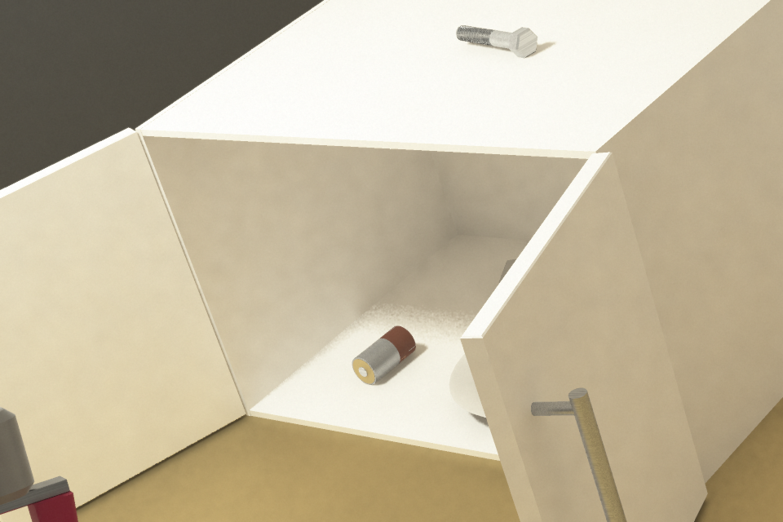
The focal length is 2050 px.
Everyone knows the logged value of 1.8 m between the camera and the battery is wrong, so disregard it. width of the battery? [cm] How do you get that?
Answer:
Distance from the camera ≈ 165.2 cm
Opposite edges: (374, 342), (393, 367)
Span in pixels = sqrt((393 - 374)^2 + (367 - 342)^2) = 31 px
Physical span = distance from the camera * span in pixels / focal length = 165.2 * 31 / 2050 = 2.5 cm
